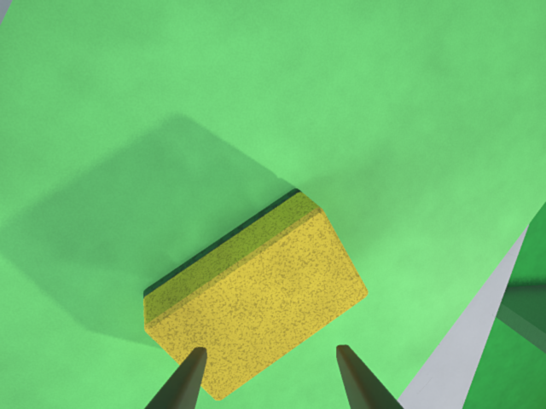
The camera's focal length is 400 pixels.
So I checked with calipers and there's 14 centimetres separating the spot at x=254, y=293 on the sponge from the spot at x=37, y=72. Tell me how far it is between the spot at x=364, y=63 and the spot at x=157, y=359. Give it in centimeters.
20.7
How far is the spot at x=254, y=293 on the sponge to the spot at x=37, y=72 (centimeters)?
14
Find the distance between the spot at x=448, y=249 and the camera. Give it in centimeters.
28.2
